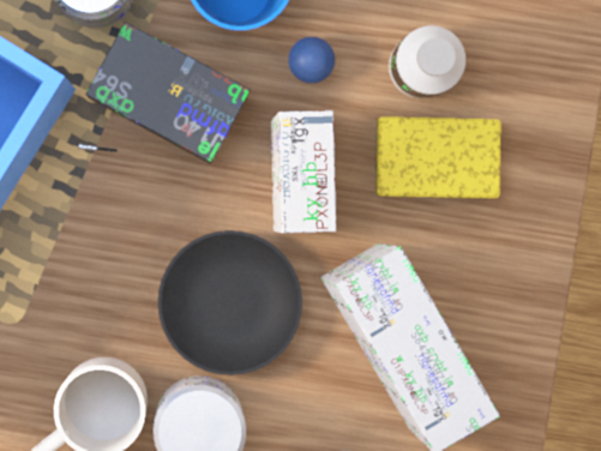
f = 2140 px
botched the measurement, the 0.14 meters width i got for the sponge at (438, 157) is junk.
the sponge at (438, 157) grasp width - 0.07 meters
